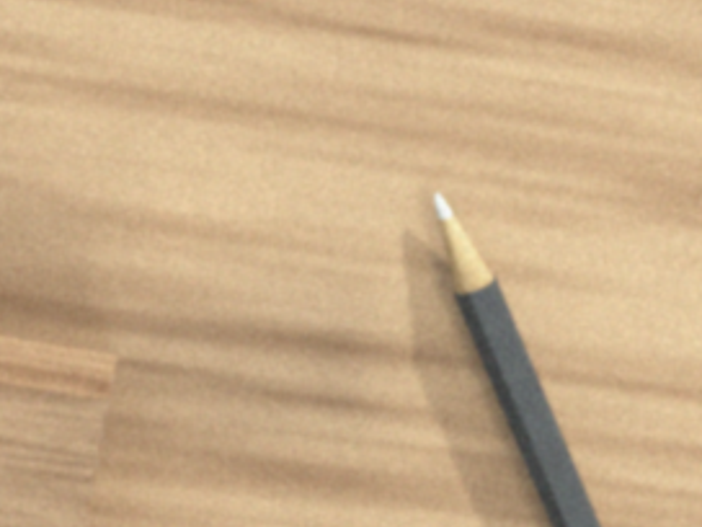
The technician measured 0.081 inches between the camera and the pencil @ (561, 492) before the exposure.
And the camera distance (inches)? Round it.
It looks closer to 7 inches, so I'd double-check that 0.081 inches.

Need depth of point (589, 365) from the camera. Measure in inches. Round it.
Roughly 8 inches from the viewpoint.

